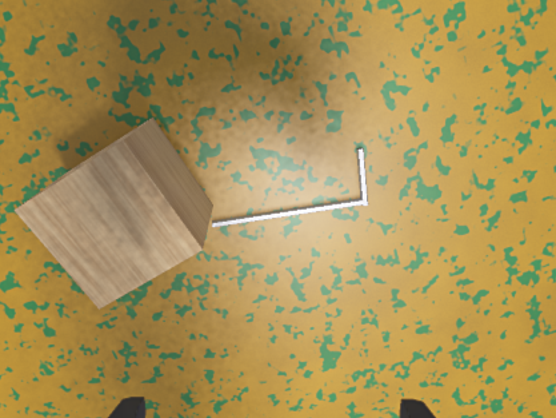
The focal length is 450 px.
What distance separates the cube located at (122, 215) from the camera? 0.179m.
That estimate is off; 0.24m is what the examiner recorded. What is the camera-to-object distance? 0.24m.
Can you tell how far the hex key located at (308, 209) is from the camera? 0.316m.
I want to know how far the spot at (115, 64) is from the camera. 0.28m.
